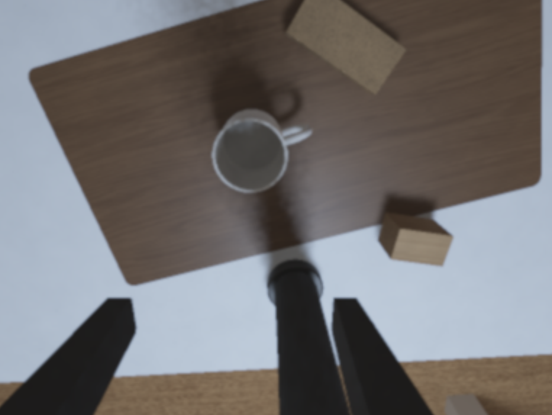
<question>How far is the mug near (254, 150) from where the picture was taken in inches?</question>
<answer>19.4 inches</answer>
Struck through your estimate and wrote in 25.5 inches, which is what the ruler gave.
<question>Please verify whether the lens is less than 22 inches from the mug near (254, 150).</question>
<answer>no</answer>
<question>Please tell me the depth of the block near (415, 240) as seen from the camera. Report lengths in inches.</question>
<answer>25.3 inches</answer>
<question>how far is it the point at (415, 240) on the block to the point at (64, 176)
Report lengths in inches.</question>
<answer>26 inches</answer>
